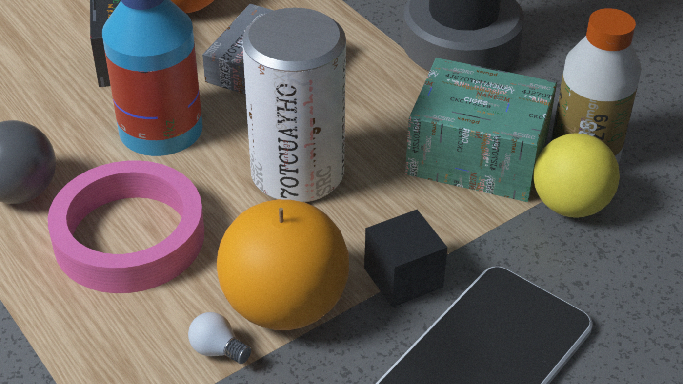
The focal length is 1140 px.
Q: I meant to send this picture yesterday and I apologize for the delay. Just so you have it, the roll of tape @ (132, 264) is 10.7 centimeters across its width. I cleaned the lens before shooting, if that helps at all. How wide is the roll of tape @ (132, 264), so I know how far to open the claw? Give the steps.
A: Actual size = 10.7 cm, as given
No estimate is needed, so the answer is 10.7 cm.
